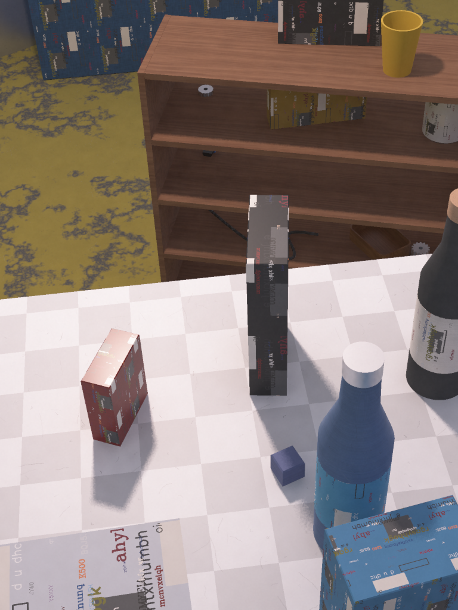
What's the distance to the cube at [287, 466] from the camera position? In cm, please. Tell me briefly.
Its depth is about 89.5 cm.
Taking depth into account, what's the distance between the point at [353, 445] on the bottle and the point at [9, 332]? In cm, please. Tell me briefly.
46 cm or so.
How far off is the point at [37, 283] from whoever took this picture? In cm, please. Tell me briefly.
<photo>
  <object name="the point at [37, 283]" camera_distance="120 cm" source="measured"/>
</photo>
According to the information above, 120 cm.
